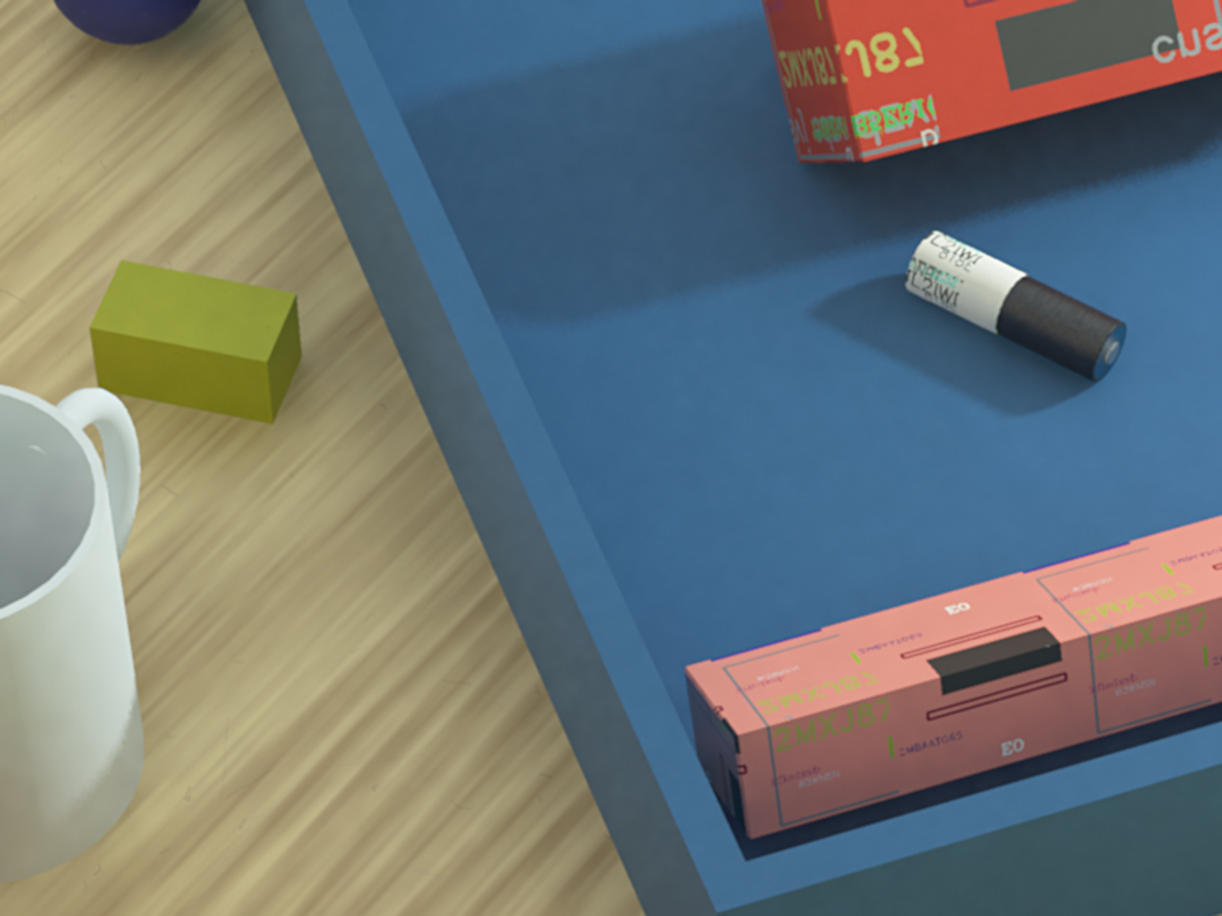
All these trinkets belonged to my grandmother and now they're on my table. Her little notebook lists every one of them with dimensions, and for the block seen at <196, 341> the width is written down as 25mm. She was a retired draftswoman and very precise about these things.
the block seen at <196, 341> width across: 25mm
